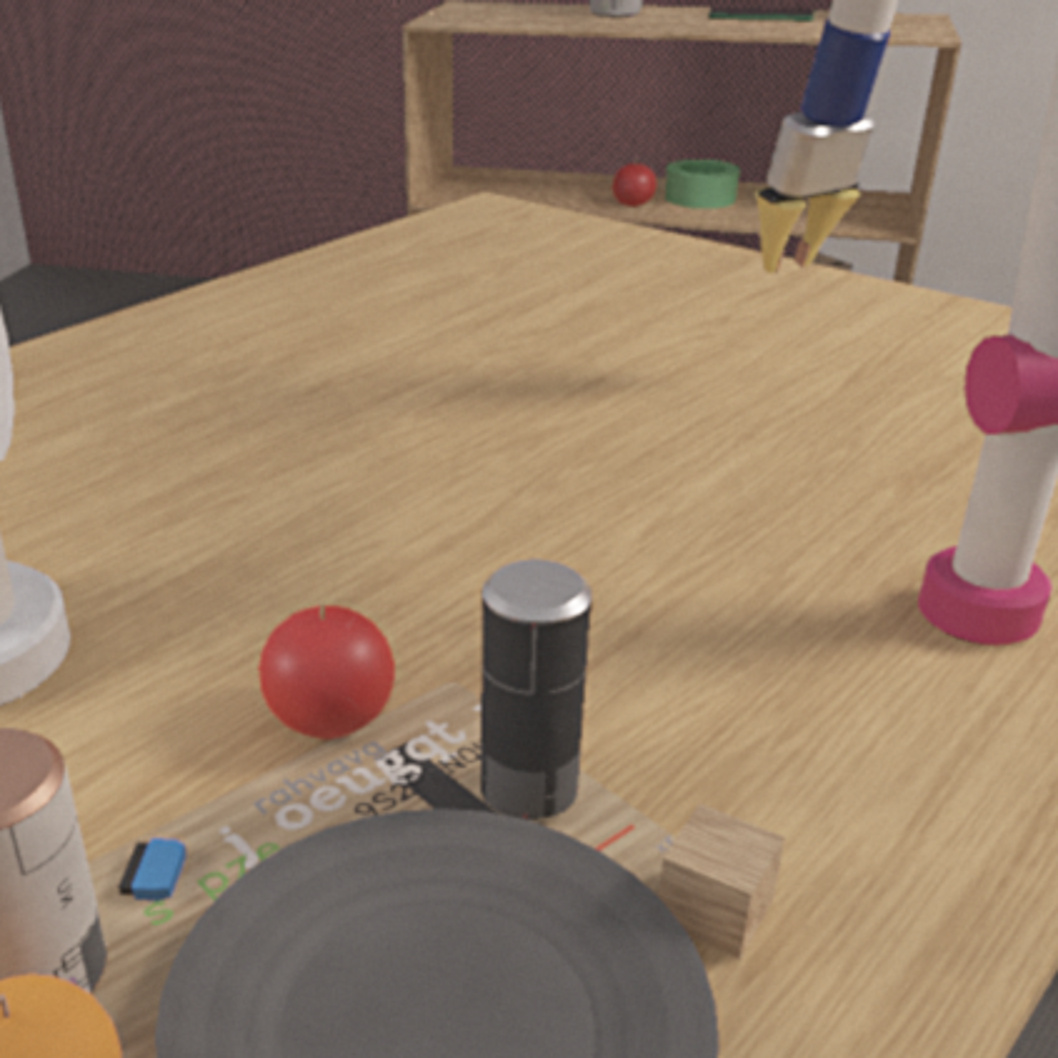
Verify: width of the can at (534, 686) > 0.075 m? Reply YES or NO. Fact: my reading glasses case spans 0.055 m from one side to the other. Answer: NO
